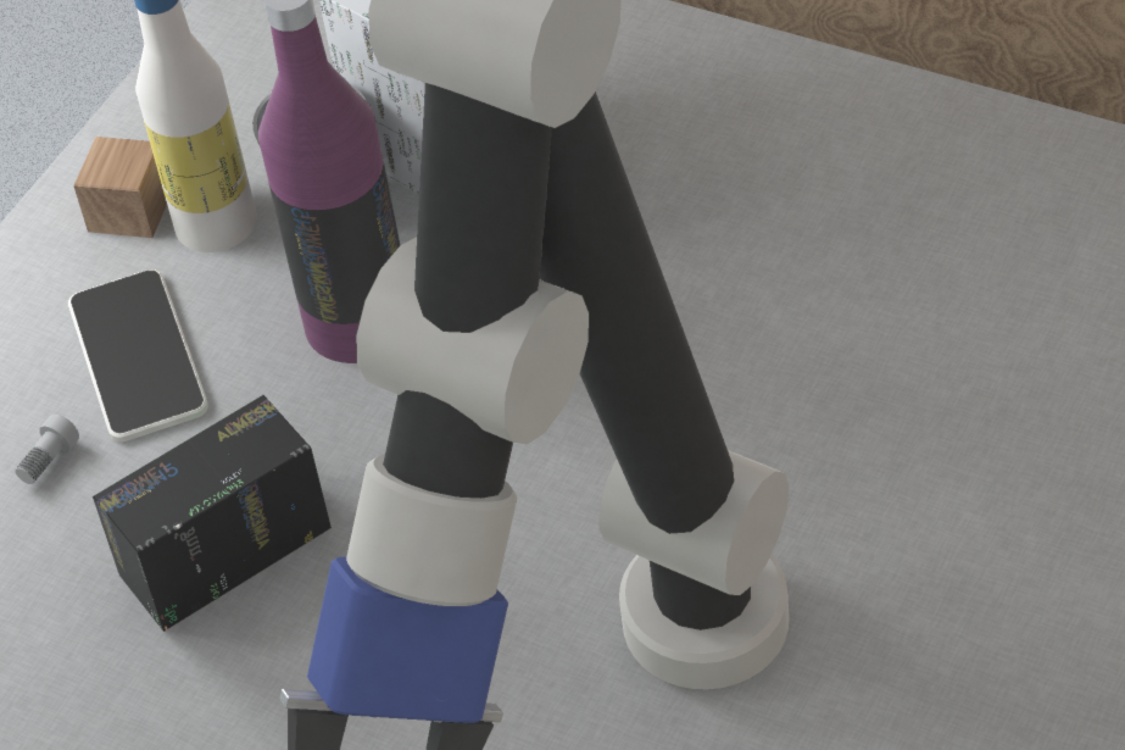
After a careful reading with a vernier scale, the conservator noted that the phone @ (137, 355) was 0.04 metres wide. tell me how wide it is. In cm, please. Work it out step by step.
Physical size = 4.0 cm (as stated)
No estimate is needed, so the answer is 4.0 cm.
